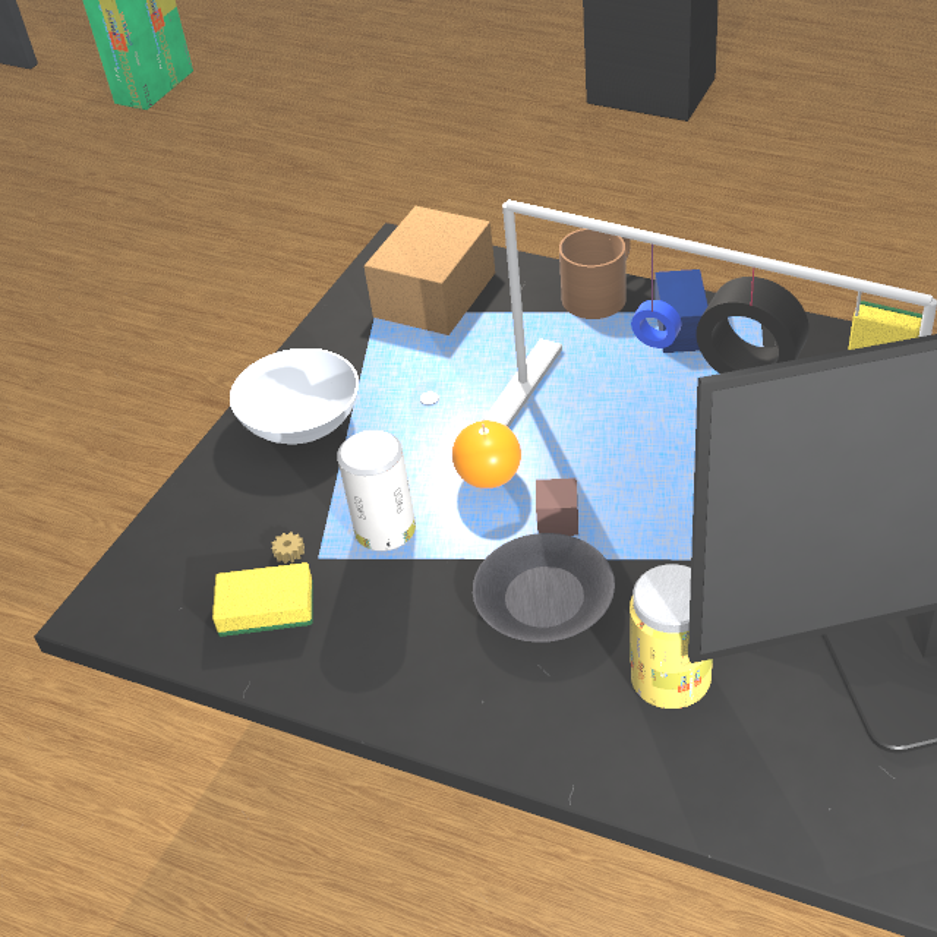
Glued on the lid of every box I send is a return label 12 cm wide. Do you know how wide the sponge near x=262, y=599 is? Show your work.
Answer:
Depth ~ 136.1 cm
Endpoints: (258, 568), (266, 629)
Span in pixels = sqrt((266 - 258)**2 + (629 - 568)**2) = 62 px
Focal length ~ 1350 px
Real span = depth * span in pixels / focal length = 136.1 * 62 / 1350 = 6.3 cm
